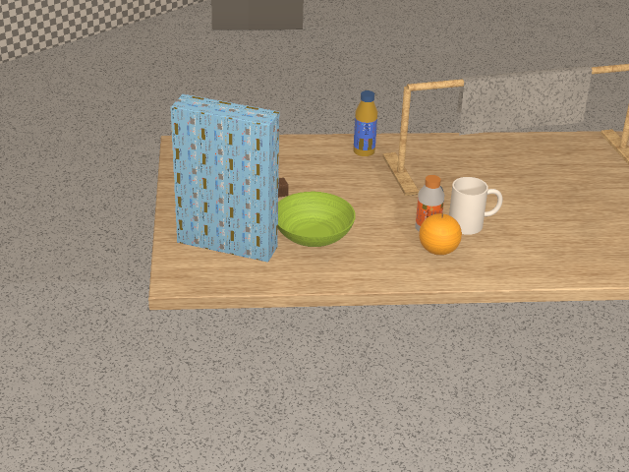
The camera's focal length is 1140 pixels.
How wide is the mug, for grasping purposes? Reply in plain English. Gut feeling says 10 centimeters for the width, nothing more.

It measures about 9 centimeters.

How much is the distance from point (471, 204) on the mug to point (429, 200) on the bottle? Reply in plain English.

It comes to 8 centimeters.

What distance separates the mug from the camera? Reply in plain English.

The mug sits about 223 centimeters away.

